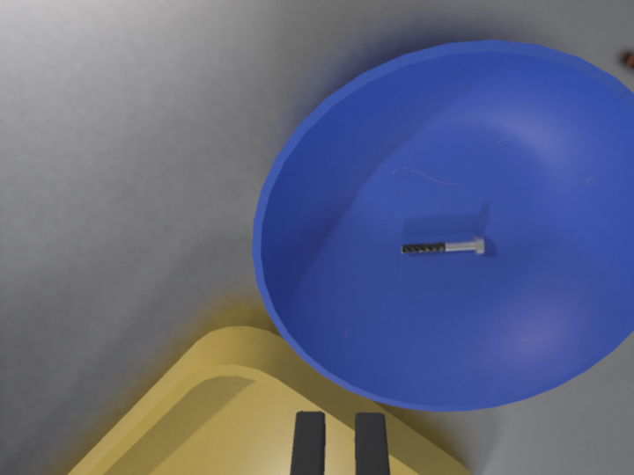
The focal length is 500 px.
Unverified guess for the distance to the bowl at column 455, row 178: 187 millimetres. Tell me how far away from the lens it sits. 185 millimetres
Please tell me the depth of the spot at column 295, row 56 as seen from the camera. 173 millimetres
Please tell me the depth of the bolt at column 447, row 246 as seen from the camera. 193 millimetres
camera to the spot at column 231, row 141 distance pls 188 millimetres
